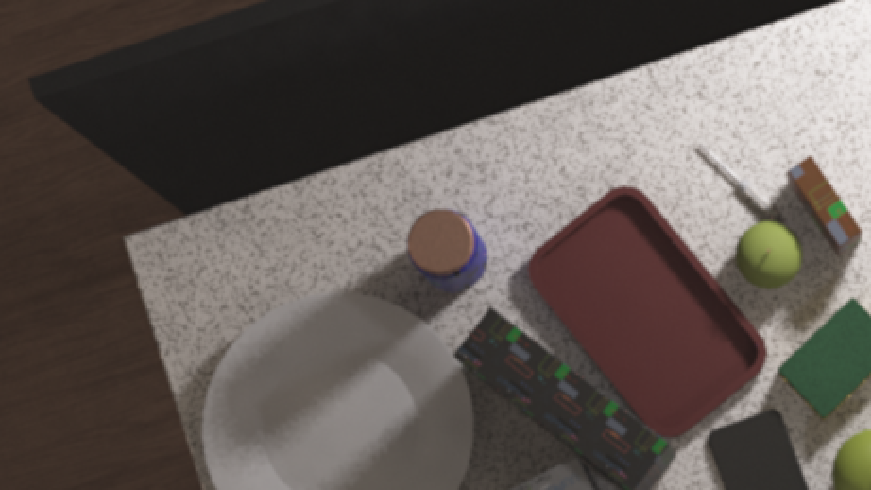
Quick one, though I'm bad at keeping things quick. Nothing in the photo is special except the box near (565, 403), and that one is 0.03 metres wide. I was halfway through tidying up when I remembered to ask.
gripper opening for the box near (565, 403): 0.03 metres
